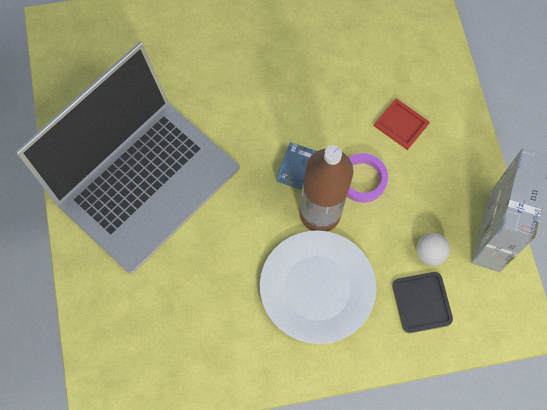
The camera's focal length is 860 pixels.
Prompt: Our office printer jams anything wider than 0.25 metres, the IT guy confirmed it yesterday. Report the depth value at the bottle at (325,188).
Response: 1.55 metres.

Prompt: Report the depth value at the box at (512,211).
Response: 1.54 metres.

